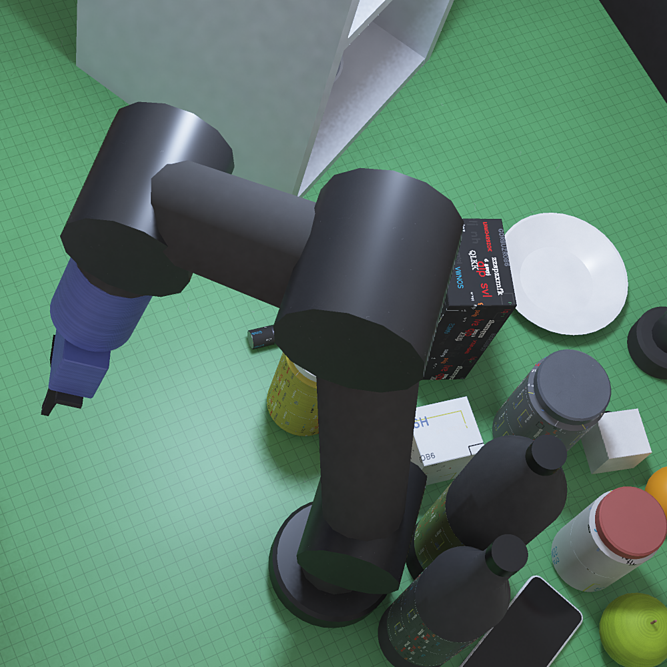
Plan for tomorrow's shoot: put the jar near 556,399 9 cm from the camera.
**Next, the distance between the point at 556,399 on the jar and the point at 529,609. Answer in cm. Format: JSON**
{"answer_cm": 22}

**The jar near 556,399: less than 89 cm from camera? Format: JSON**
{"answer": false}

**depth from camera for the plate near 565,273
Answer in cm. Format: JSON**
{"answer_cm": 148}

